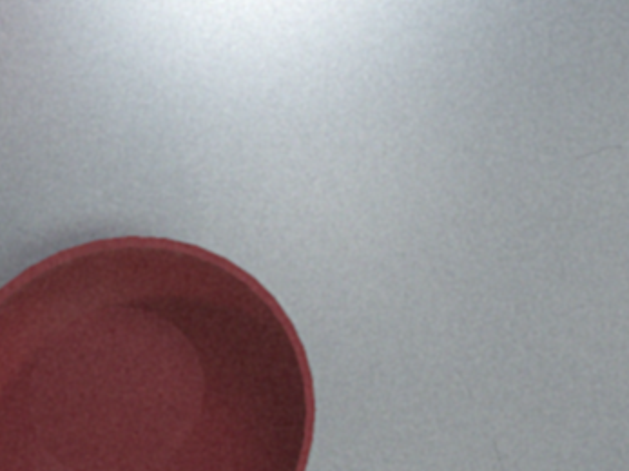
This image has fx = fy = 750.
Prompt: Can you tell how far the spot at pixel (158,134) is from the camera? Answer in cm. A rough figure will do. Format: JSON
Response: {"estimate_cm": 24}

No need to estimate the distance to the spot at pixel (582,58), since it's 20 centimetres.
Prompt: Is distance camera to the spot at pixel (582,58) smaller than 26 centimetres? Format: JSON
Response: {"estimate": true}

